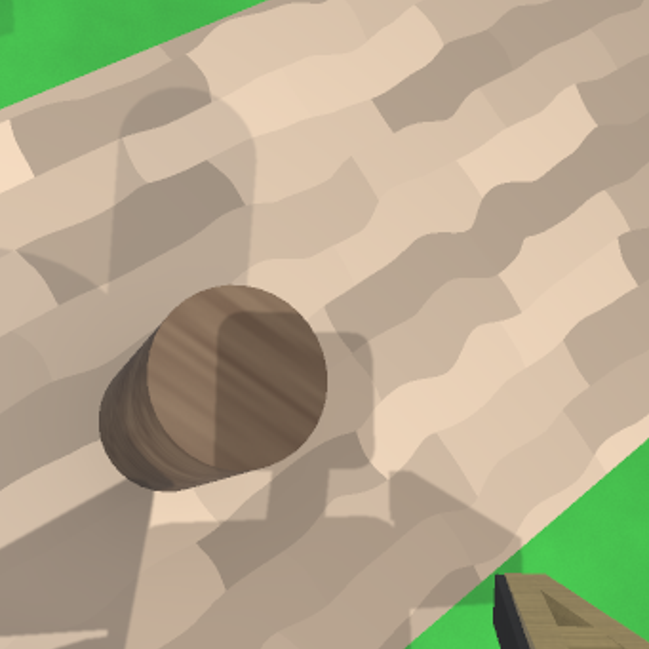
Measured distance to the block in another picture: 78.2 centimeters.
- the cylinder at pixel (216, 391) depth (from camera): 19.6 centimeters.
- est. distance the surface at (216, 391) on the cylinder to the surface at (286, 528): 9 centimeters.
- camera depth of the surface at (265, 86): 30.5 centimeters.
